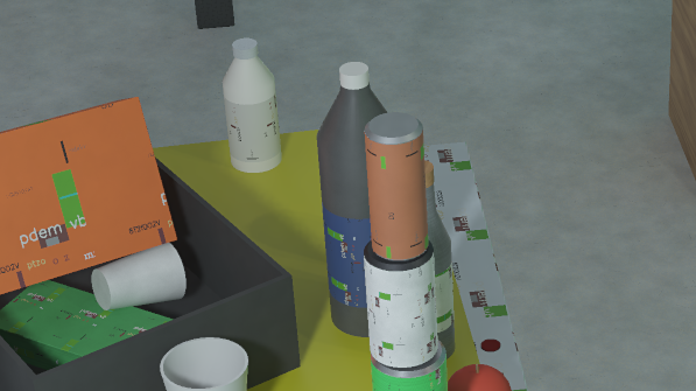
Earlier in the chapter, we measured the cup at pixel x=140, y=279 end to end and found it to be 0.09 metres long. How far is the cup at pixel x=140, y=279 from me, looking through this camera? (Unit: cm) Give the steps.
True size ≈ 9.0 cm (your figure)
Edge pixels: (94, 294), (183, 267)
Size in the image = sqrt((183 - 94)^2 + (294 - 267)^2) = 93 px
Focal length ≈ 2110 px
Depth = focal length * true size / size in the image = 2110 * 9.0 / 93 = 204.2 cm
